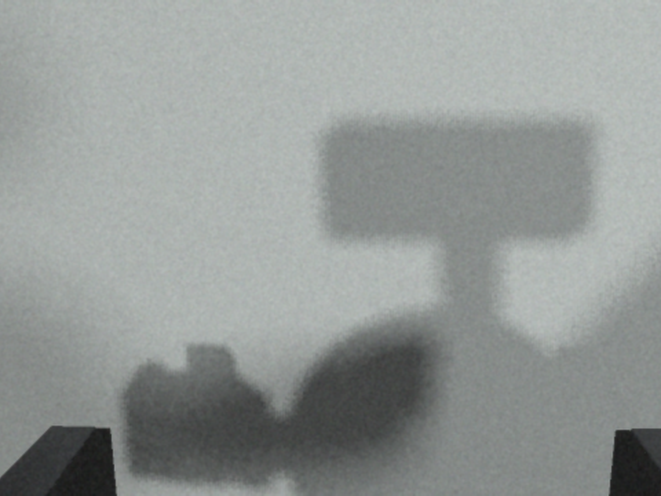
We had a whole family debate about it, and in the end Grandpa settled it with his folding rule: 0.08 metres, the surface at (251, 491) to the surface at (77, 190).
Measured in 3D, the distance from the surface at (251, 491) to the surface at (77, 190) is 0.08 metres.
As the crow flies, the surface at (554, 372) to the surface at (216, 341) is 0.08 metres.
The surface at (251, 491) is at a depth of 0.17 metres.
